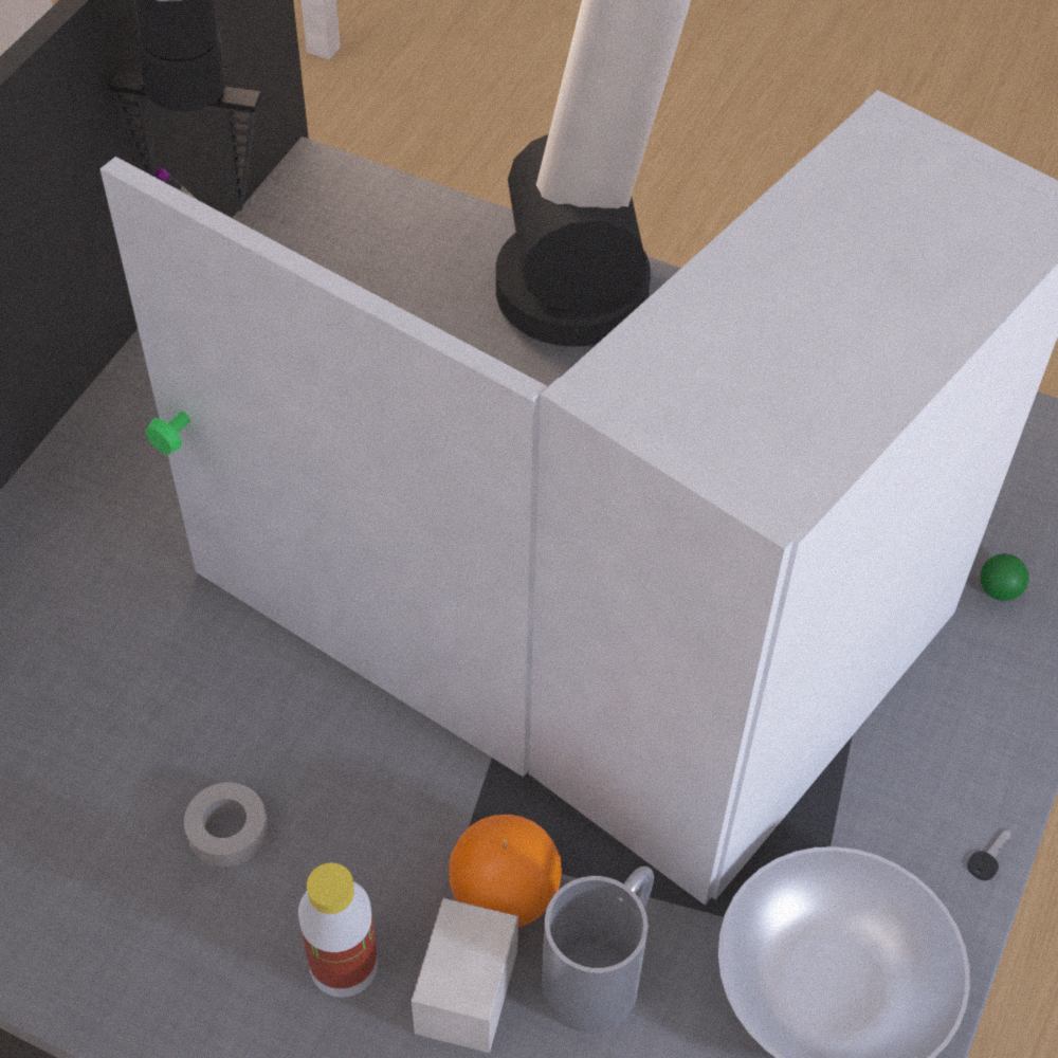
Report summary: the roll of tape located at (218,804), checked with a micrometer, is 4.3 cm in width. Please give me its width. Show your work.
True size ≈ 4.3 cm (as stated)
There's nothing to calculate: the width is 4.3 cm.
